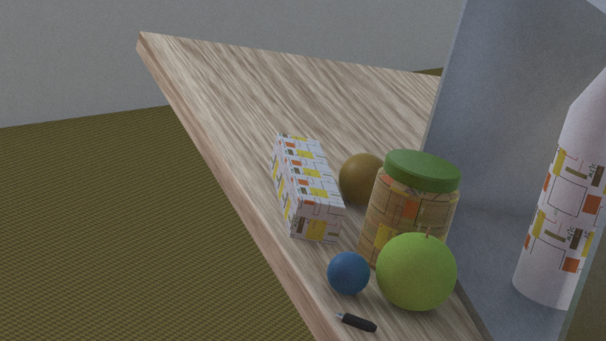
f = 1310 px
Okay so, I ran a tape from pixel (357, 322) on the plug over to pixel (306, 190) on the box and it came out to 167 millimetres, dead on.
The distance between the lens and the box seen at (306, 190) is 1052 millimetres.
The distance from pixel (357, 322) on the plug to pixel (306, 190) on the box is 167 millimetres.
